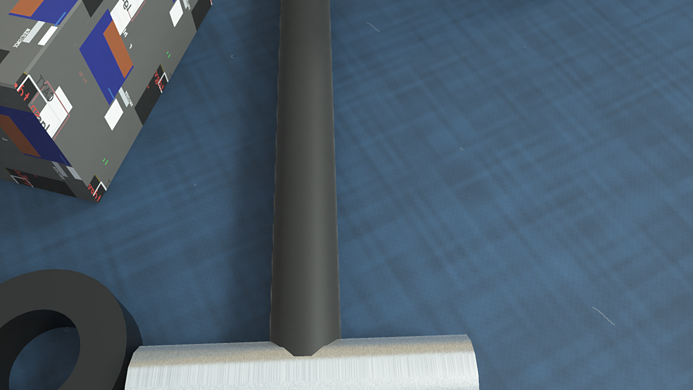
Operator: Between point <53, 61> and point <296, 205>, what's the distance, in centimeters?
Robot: 9.7 centimetres
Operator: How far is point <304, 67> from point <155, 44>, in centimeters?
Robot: 7 centimetres
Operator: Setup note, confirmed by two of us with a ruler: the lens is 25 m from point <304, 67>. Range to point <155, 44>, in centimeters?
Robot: 25.6 centimetres
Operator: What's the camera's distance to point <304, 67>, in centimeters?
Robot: About 24.7 centimetres, going by the photo. Is 25 m a typo?
